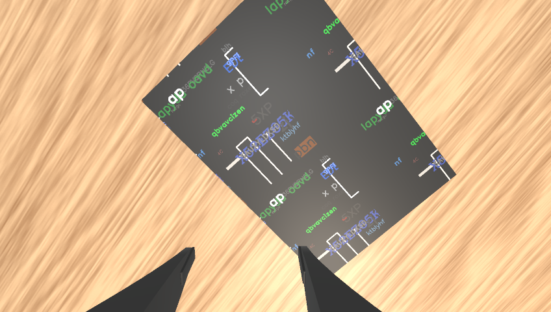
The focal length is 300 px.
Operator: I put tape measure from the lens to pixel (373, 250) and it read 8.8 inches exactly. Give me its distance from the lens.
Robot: It's 8.8 inches.
